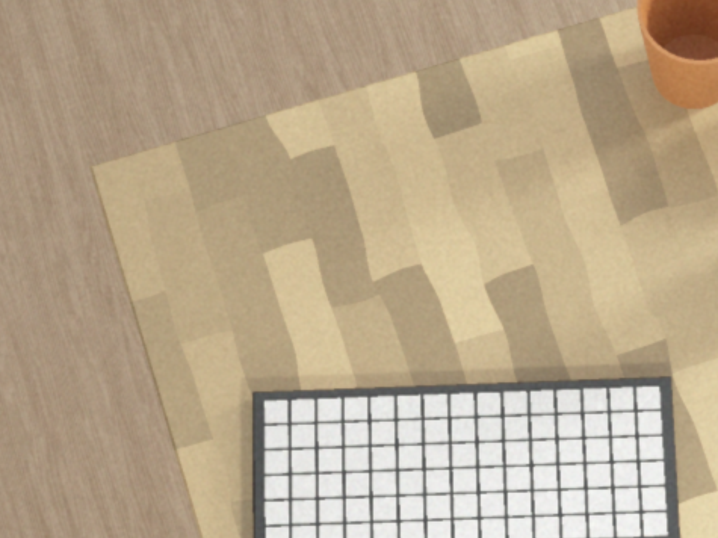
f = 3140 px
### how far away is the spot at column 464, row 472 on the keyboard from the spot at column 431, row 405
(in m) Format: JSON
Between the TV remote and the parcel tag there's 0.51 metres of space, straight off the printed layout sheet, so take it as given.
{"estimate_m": 0.06}

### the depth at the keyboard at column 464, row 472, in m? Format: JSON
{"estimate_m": 2.22}

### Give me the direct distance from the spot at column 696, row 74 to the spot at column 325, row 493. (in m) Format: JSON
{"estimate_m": 0.4}

